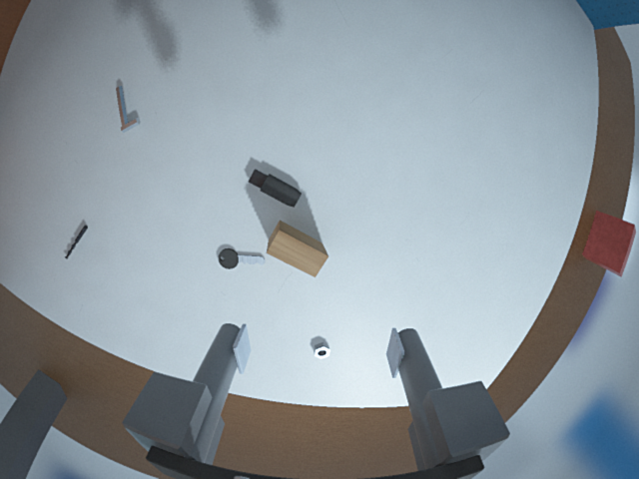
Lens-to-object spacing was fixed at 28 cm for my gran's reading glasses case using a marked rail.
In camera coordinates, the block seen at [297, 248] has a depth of 19 cm.
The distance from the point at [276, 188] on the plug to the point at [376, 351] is 22 cm.
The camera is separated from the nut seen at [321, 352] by 26 cm.
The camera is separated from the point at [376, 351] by 28 cm.
